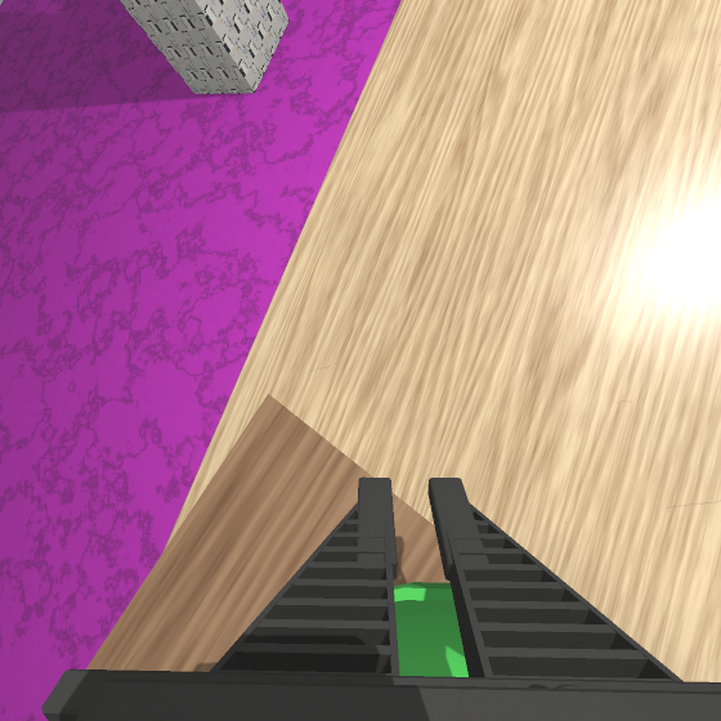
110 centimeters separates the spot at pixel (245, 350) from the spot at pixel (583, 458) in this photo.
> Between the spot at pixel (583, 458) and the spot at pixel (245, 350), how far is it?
110 centimeters
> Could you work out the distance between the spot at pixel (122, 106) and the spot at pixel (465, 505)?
247.1 centimeters
